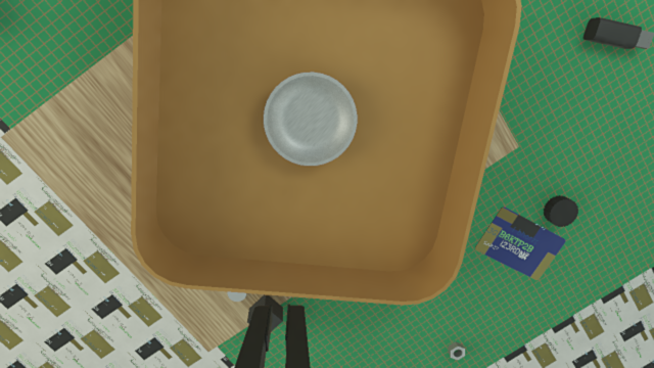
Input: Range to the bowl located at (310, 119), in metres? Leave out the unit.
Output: 0.393
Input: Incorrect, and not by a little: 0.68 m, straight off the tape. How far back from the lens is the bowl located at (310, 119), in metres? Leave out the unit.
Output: 0.68
